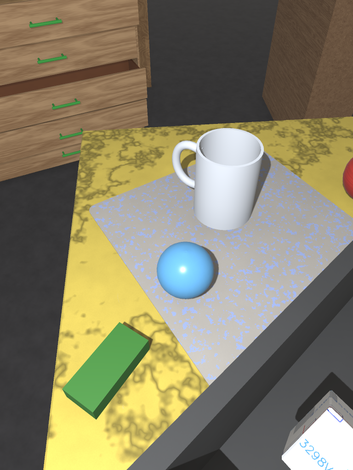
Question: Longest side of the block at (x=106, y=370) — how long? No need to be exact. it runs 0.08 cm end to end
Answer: I think there's been a mix-up: it looks like 0.08 m, not 0.08 cm.

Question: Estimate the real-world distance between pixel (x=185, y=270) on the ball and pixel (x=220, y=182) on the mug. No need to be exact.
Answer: 0.11 m or so.

